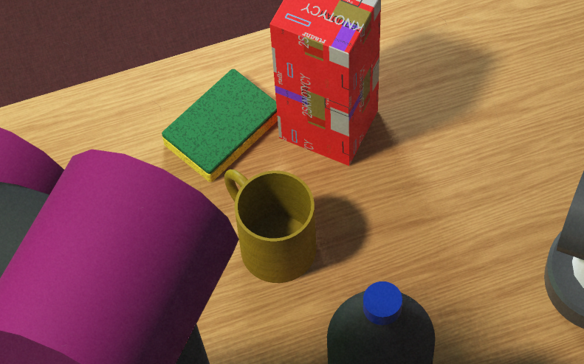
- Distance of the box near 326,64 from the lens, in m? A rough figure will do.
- ~1.5 meters.
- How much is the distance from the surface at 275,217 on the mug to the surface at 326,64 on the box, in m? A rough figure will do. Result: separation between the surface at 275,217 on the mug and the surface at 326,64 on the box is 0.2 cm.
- That 0.2 cm doesn't fit this picture. I'd estimate 0.2 meters.
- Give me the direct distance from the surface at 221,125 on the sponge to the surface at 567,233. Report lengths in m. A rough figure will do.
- ~0.4 meters.
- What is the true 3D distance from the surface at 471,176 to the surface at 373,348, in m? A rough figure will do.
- ~0.4 meters.
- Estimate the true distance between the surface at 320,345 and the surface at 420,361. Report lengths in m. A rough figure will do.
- ~0.3 meters.
